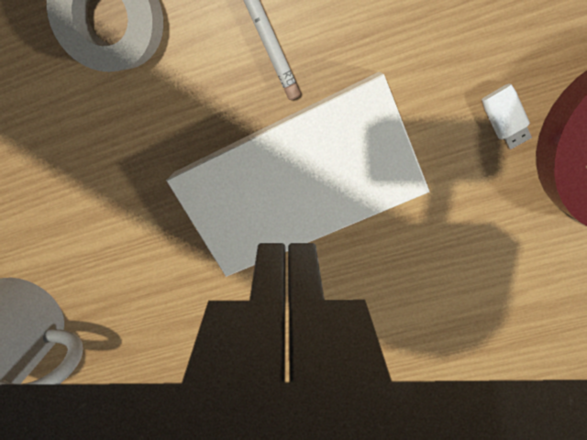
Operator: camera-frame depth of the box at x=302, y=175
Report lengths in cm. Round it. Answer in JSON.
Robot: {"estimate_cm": 27}
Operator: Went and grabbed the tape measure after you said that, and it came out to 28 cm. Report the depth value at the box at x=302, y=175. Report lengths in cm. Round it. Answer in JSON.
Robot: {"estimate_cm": 28}
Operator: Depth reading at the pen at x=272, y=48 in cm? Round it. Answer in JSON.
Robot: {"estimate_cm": 26}
